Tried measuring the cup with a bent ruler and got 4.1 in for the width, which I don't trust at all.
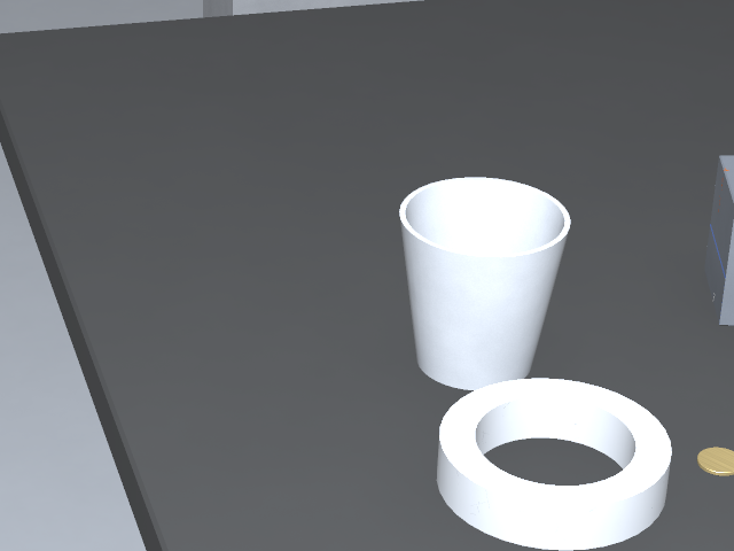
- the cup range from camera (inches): 43.3
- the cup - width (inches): 3
